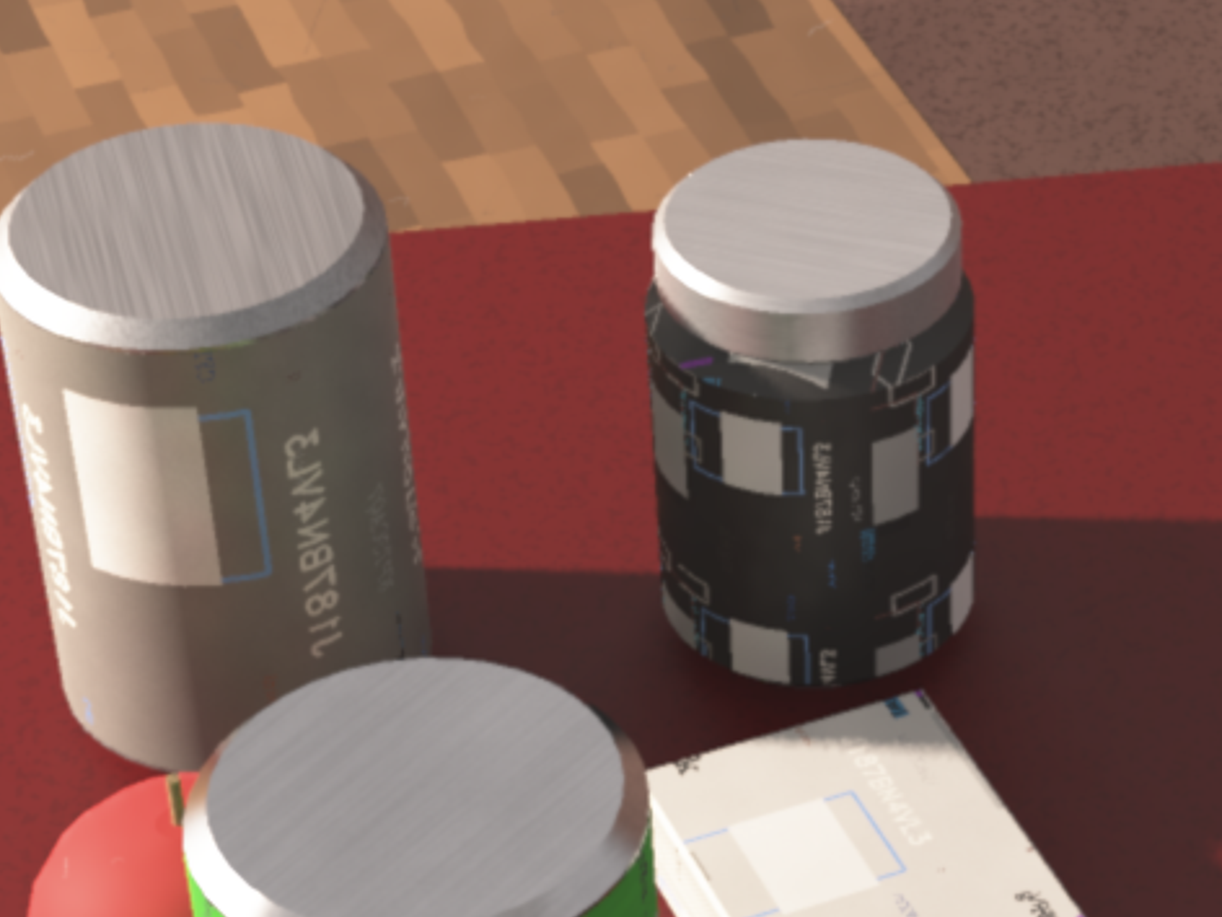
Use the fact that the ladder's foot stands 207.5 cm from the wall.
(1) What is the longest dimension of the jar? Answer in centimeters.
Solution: 10.8
